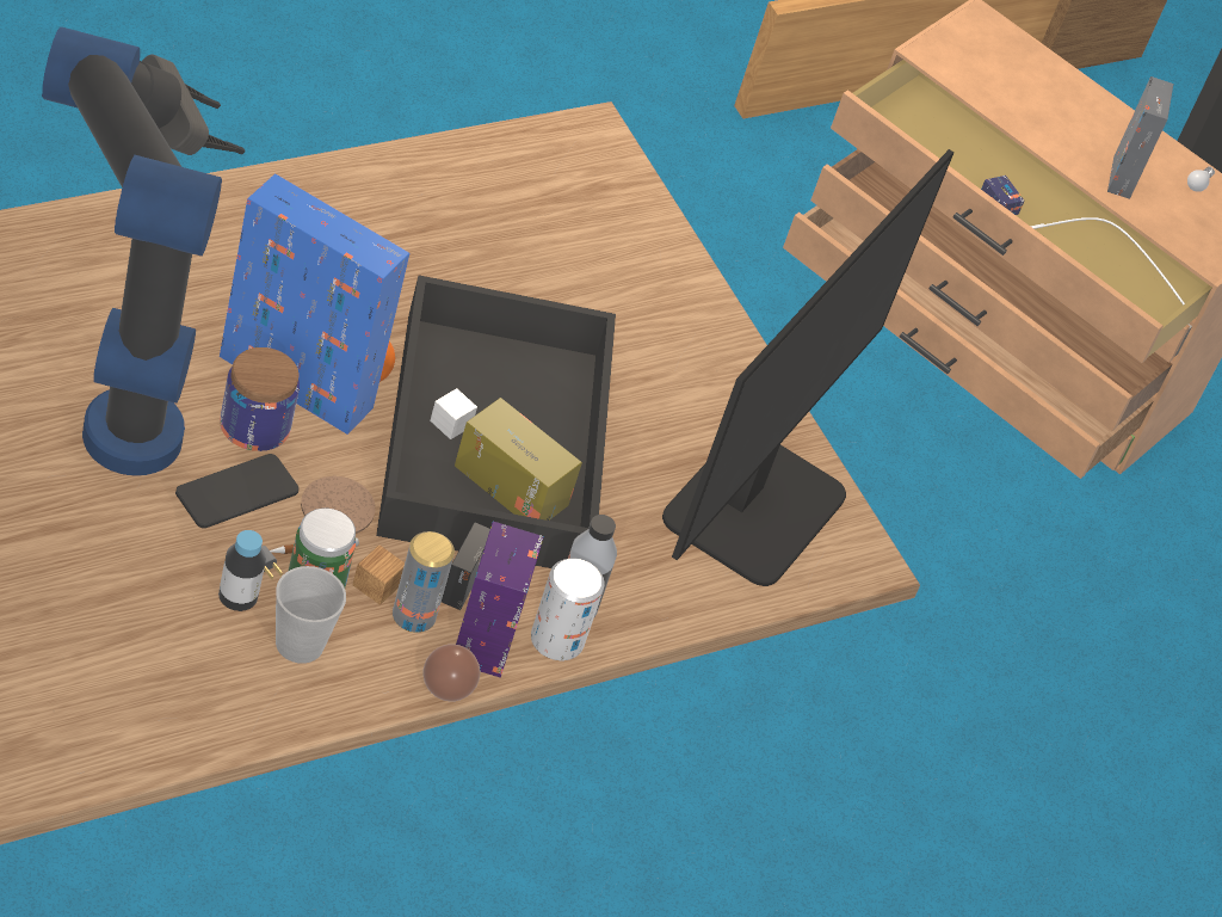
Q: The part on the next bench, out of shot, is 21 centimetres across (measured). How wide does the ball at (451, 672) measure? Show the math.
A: Distance from the camera ≈ 358.5 cm
Opposite edges: (424, 673), (479, 673)
Size in the image = 479 − 424 = 55 px
Focal length ≈ 3090 px
Physical size = distance from the camera × size in the image ÷ focal length = 358.5 × 55 ÷ 3090 = 6.4 cm
